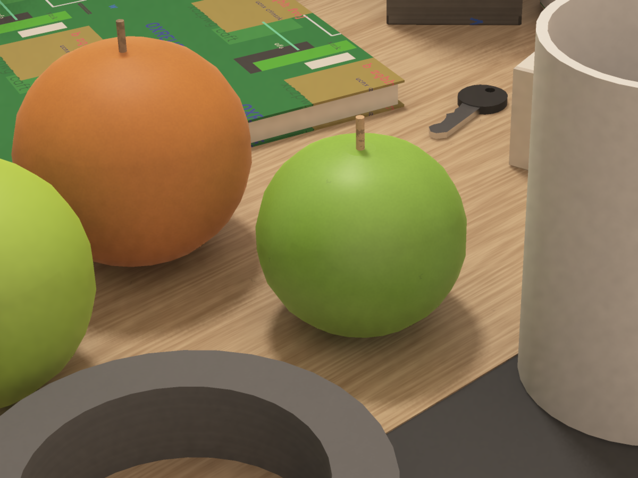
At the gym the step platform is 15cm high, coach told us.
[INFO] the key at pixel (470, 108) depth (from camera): 58cm
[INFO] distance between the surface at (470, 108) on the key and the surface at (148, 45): 15cm
